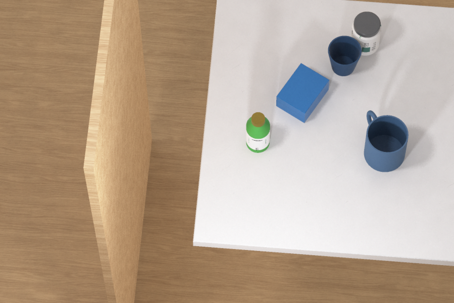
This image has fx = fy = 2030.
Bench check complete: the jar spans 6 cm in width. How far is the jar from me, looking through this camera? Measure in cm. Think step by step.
Actual span ≈ 6.0 cm (as stated)
Edge pixels: (351, 32), (380, 35)
Span in pixels = √((380 − 351)² + (35 − 32)²) = 29 px
Distance from the camera = focal length × actual span / span in pixels = 2030 × 6.0 / 29 = 420.0 cm
